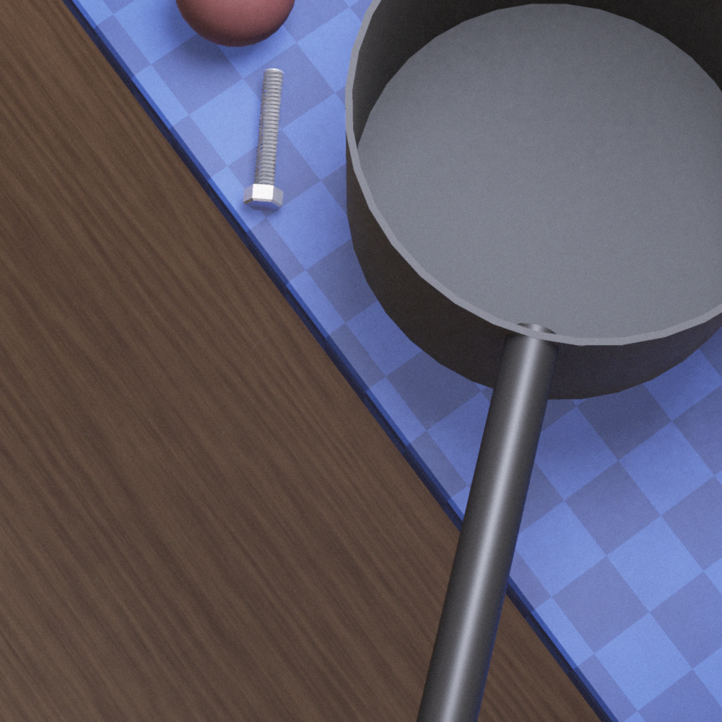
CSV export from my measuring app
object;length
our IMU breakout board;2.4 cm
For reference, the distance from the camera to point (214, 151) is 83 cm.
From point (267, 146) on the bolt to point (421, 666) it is 71 cm.
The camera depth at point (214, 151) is 83 cm.
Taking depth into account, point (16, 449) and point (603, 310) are 76 cm apart.
